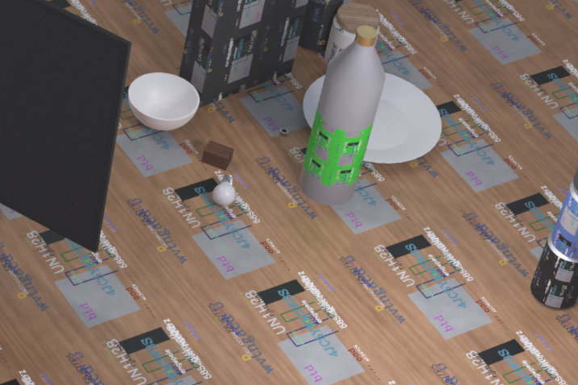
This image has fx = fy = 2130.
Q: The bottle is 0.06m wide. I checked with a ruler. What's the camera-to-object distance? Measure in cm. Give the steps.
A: Actual span: about 6.0 cm (your figure)
Edge pixels: (317, 108), (373, 122)
Span in pixels = sqrt((373 - 317)^2 + (122 - 108)^2) = 58 px
Depth = focal length * actual span / span in pixels = 2130 * 6.0 / 58 = 220.3 cm
